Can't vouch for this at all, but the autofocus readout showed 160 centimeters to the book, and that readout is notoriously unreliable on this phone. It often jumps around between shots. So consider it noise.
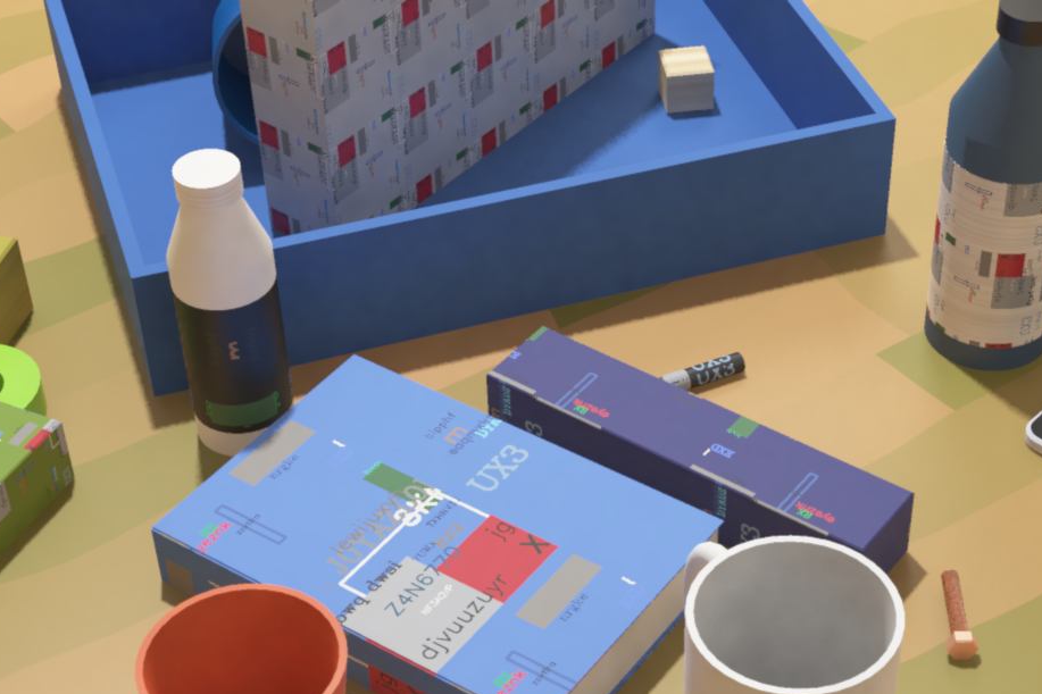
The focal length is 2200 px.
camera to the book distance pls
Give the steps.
True span ≈ 21.4 cm
Endpoints: (246, 446), (646, 658)
Span in pixels = sqrt((646 - 246)^2 + (658 - 446)^2) = 453 px
Distance from the camera = focal length * true span / span in pixels = 2200 * 21.4 / 453 = 103.9 cm
